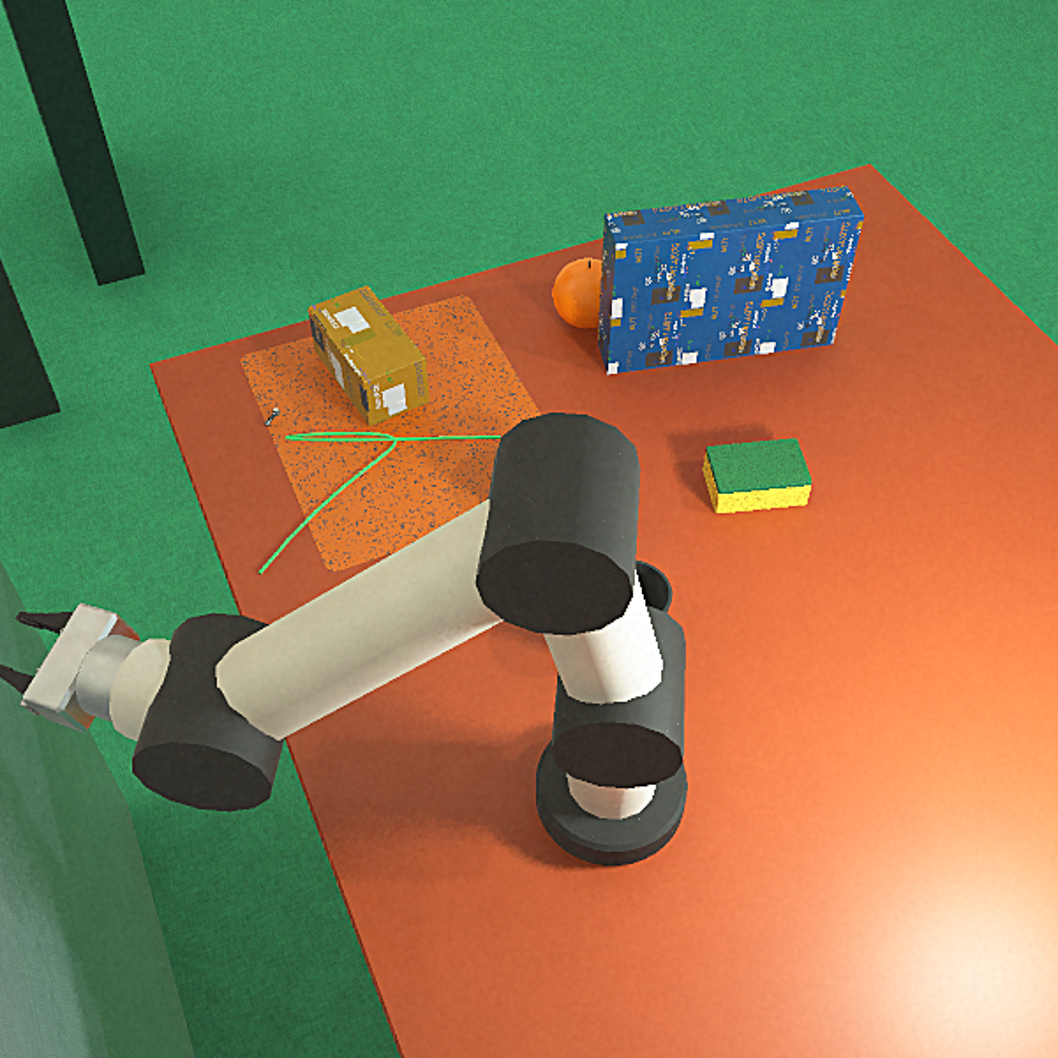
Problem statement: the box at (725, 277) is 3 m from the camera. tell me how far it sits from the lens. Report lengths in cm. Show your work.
Depth = 300.0 cm (as stated)
Answer: 300.0 cm
